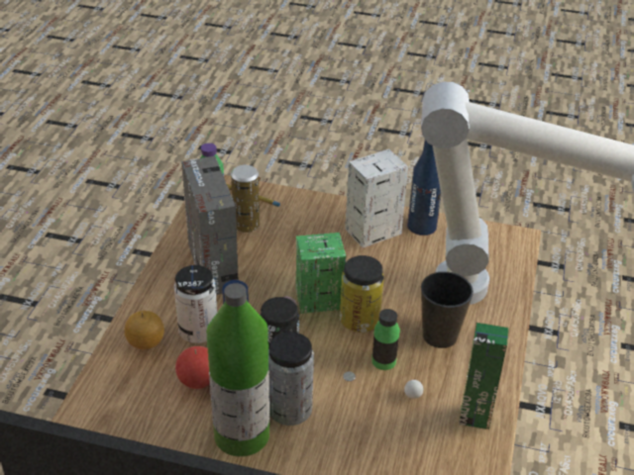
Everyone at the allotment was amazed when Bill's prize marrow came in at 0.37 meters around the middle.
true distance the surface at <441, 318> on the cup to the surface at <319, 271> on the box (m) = 0.23
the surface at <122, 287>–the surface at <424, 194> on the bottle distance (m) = 1.27
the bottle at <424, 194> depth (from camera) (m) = 1.84
